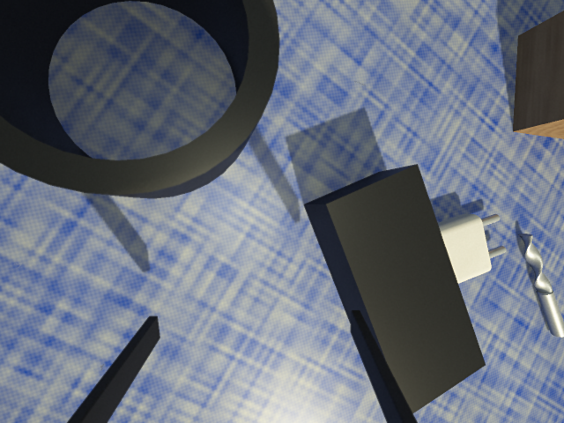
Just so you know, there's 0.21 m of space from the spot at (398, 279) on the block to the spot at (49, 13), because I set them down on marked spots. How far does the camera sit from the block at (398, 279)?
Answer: approximately 0.15 m
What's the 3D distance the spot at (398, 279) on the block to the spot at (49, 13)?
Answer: 0.21 m
